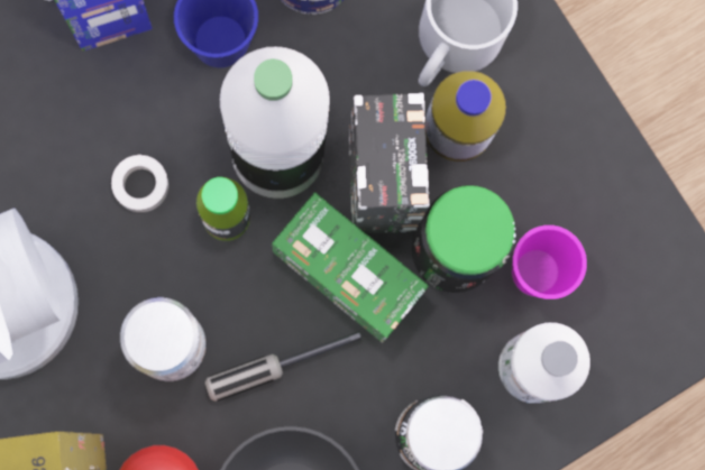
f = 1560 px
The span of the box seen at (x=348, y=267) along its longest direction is 0.13 m.
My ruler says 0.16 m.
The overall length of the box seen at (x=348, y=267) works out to 0.16 m.
